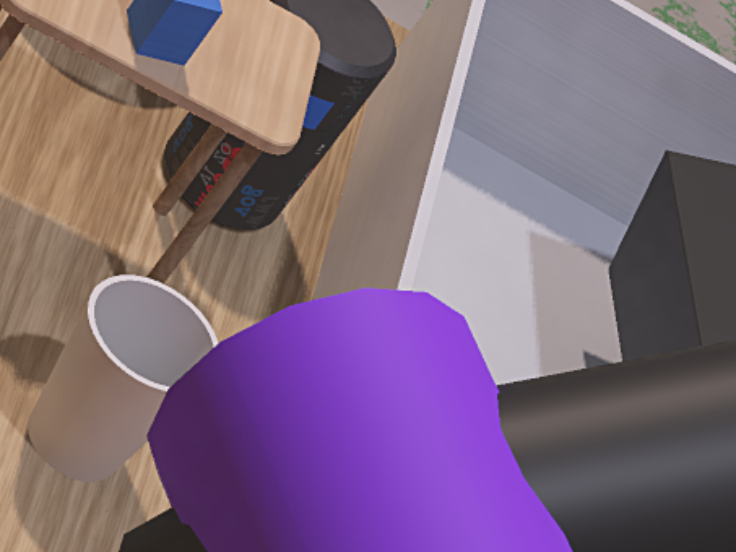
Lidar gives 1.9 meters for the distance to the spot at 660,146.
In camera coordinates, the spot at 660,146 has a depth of 1.9 meters.
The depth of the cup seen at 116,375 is 1.6 meters.
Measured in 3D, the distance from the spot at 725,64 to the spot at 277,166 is 0.2 meters.
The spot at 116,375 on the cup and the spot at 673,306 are 0.3 meters apart.
